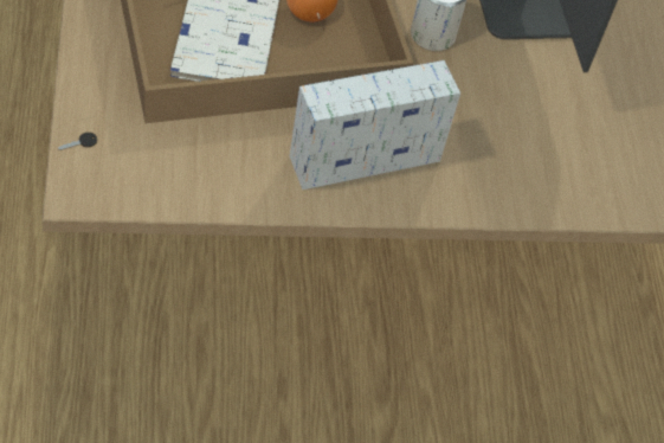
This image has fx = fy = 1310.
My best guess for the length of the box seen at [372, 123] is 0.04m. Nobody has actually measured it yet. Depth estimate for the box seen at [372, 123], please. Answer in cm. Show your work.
Real size ≈ 23.3 cm
Opposite edges: (293, 139), (455, 110)
Apparent size = √((455 - 293)² + (139 - 110)²) = 165 px
Depth = focal length · real size / apparent size = 1310 · 23.3 / 165 = 185.0 cm
